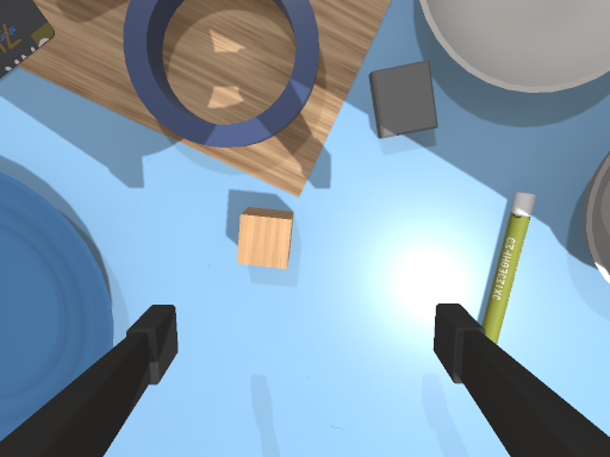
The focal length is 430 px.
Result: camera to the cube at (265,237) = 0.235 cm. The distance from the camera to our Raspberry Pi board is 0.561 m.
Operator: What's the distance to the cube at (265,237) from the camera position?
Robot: It looks closer to 0.235 m, so I'd double-check that 0.235 cm.
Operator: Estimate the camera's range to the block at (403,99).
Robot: 0.231 m
